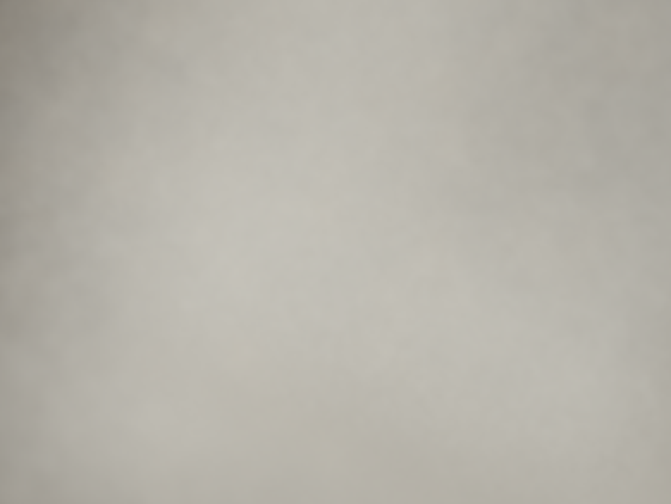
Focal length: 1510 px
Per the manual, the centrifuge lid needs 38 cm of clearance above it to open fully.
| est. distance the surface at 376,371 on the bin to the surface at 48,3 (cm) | 5 |
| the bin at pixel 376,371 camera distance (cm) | 15 |
